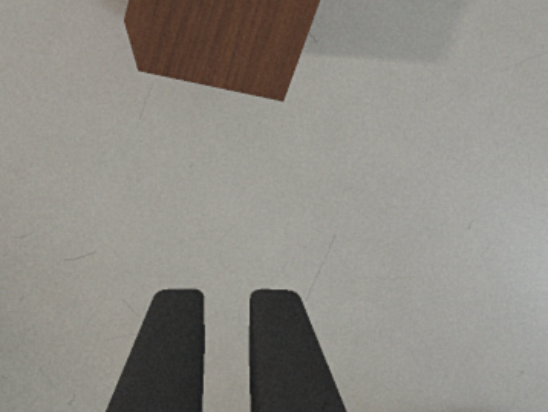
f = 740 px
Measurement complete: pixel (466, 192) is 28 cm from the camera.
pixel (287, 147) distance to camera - 24.9 cm
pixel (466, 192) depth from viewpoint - 28 cm
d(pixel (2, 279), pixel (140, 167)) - 6.2 cm
